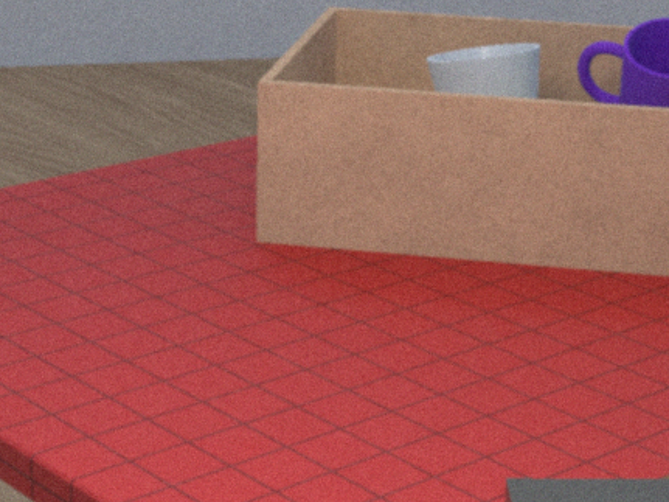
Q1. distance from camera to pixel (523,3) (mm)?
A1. 4597 millimetres

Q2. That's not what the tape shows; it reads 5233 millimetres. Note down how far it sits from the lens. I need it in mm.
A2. 5233 millimetres

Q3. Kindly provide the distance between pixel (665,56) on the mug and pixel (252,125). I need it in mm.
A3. 2842 millimetres

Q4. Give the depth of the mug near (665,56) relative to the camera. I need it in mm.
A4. 1709 millimetres

